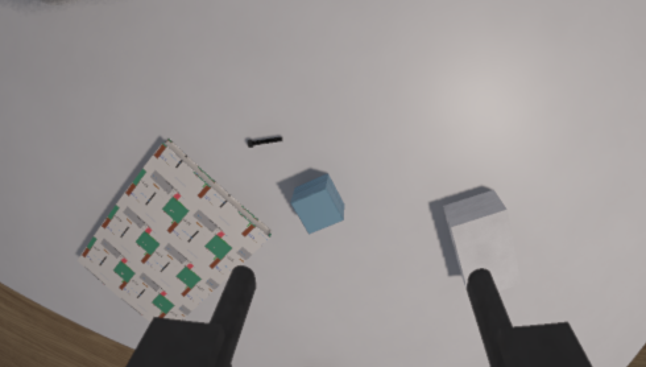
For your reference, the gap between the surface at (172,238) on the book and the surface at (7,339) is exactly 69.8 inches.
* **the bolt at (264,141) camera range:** 15.7 inches
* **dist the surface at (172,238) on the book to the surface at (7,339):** 69.8 inches
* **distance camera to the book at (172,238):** 17.2 inches
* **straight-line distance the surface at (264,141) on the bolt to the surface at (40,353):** 70.3 inches
